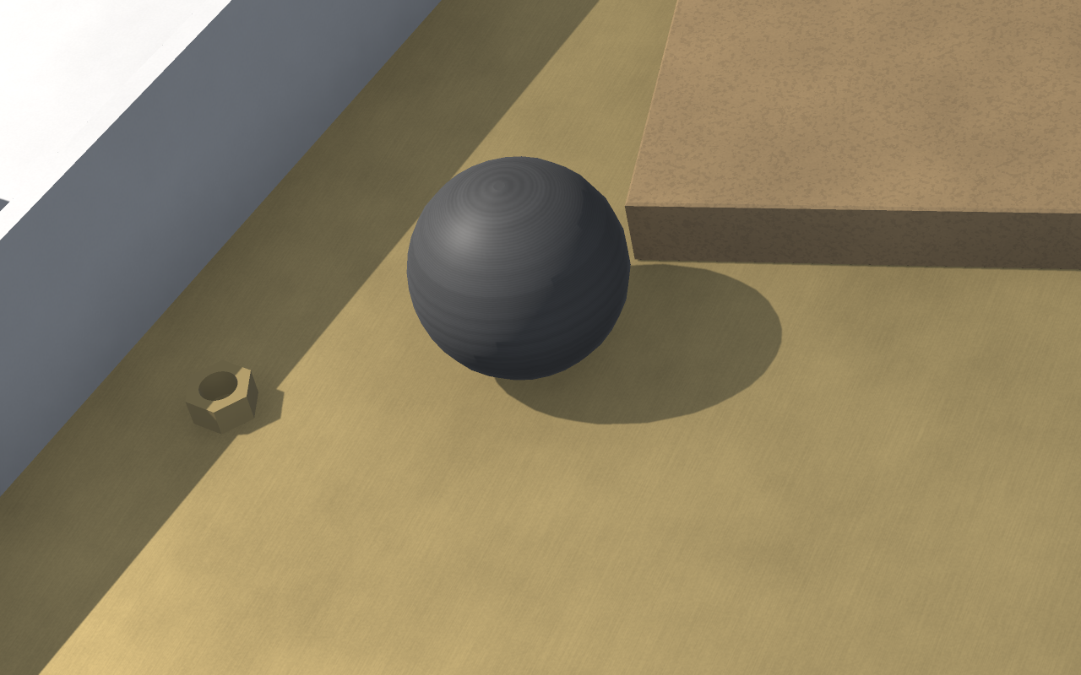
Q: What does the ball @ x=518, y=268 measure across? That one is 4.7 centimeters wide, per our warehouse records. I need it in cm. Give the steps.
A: Actual size = 4.7 cm (from the question)
So the width is 4.7 cm.
